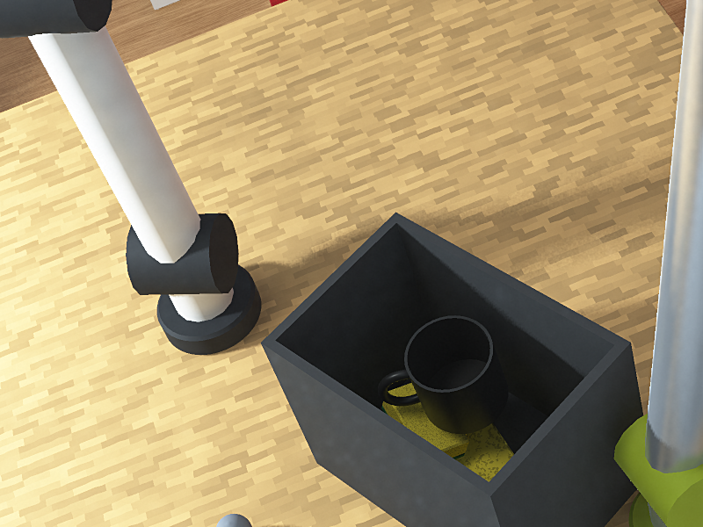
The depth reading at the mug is 163 centimetres.
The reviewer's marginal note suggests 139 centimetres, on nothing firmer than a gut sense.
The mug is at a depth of 163 centimetres.
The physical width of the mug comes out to 12 centimetres.
